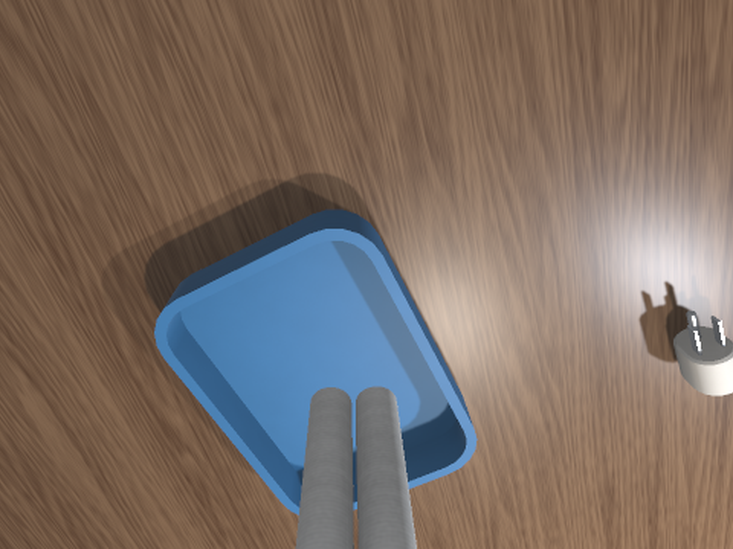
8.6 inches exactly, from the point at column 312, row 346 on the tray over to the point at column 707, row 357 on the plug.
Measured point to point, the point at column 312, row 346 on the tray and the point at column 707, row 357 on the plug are 8.6 inches apart.
